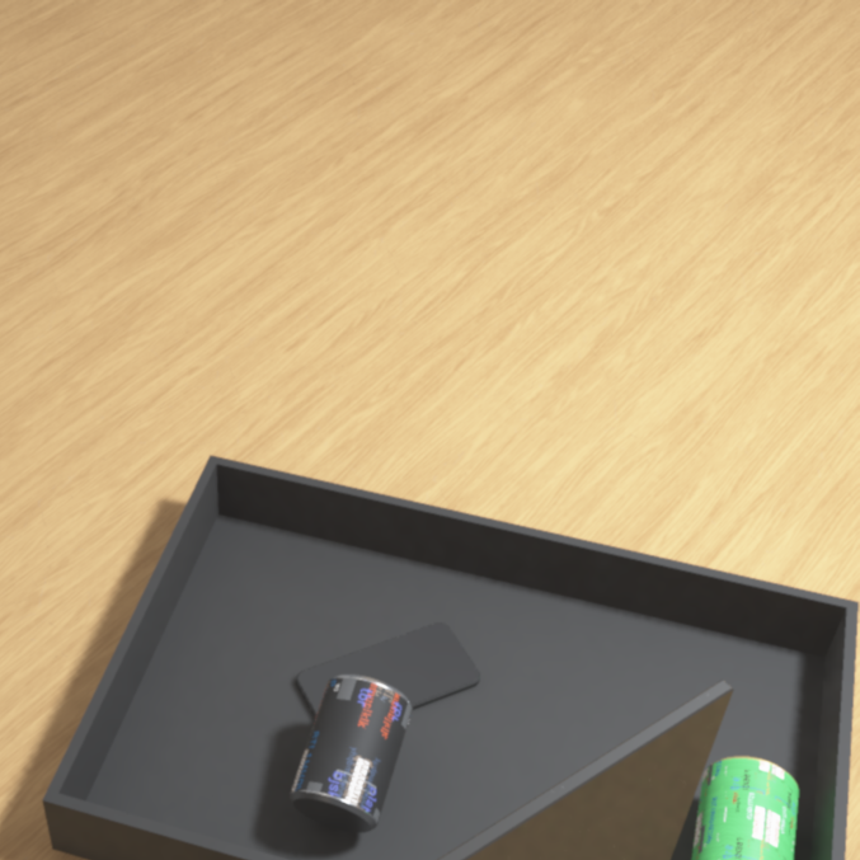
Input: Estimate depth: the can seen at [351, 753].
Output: 118.1 cm.
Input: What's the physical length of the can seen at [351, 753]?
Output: 12.3 cm.
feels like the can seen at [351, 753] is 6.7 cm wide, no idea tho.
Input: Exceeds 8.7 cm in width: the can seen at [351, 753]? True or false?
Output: False.
